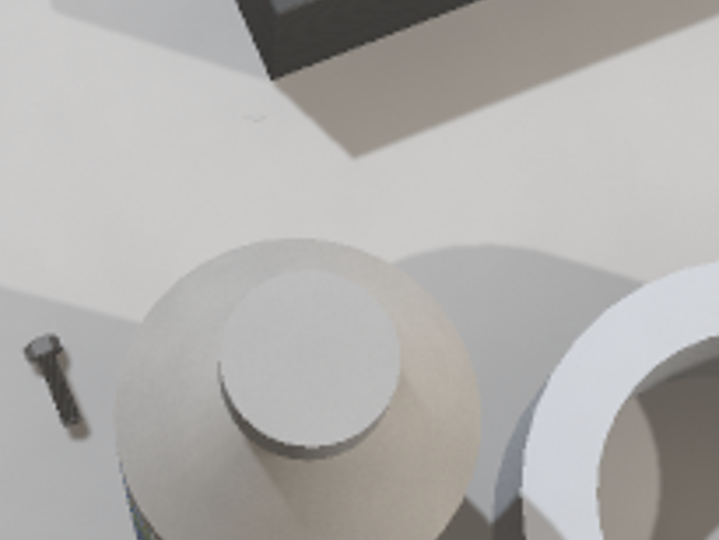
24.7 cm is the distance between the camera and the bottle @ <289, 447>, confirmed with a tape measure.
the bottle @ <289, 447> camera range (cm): 24.7
